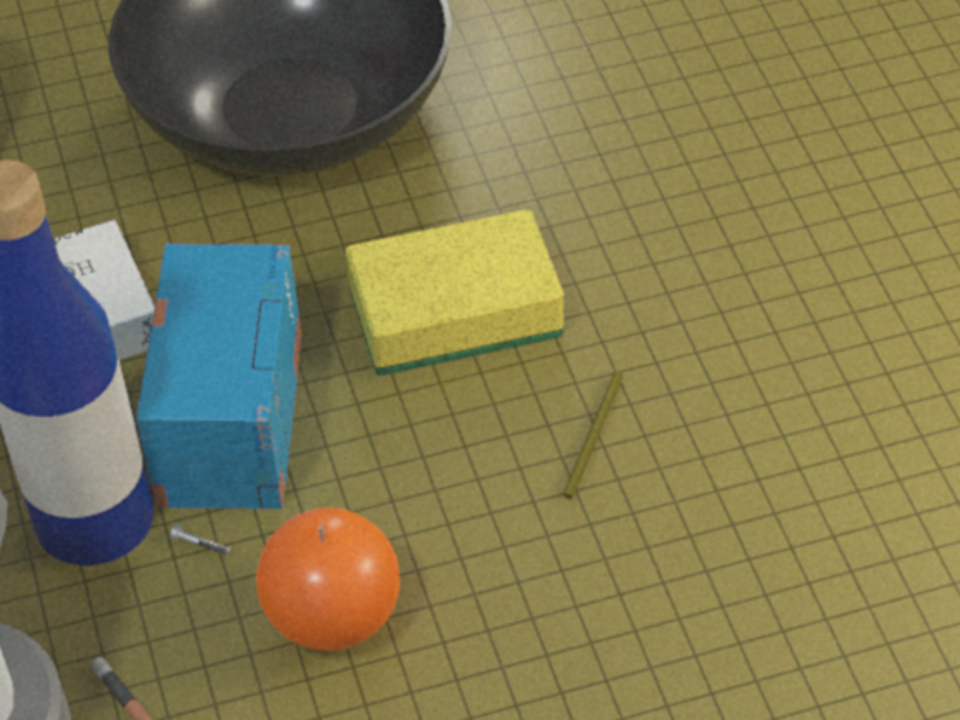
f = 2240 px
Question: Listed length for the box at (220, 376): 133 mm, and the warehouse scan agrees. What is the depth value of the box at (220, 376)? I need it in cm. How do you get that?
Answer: Physical size: about 13.3 cm (given)
Opposite edges: (204, 506), (233, 246)
Size in pixels = sqrt((233 - 204)^2 + (506 - 246)^2) = 262 px
Distance = focal length * physical size / size in pixels = 2240 * 13.3 / 262 = 113.7 cm
